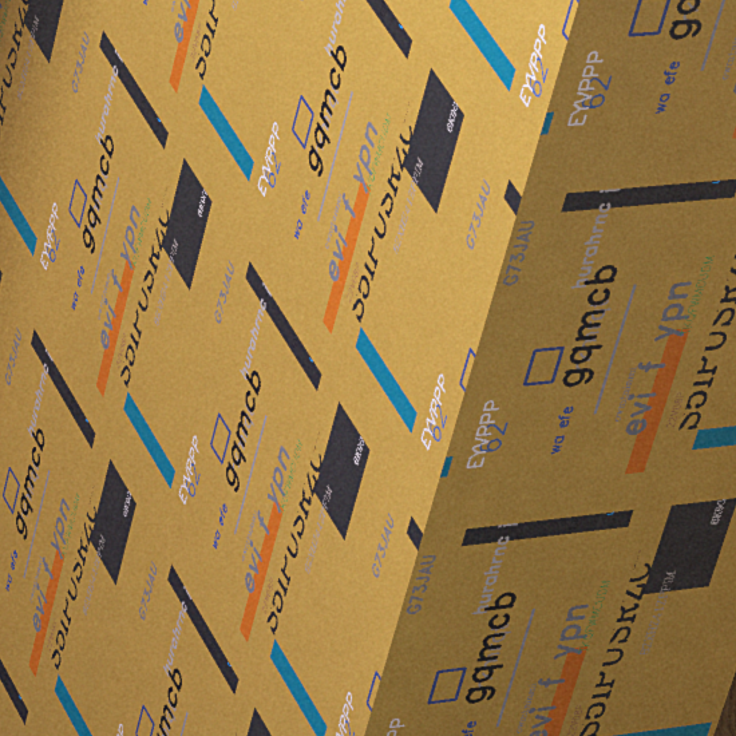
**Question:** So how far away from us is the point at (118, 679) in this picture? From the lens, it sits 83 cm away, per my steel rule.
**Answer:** 83 cm

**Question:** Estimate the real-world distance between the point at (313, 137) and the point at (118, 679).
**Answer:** about 11.6 cm

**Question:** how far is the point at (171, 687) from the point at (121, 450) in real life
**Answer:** about 3.8 cm

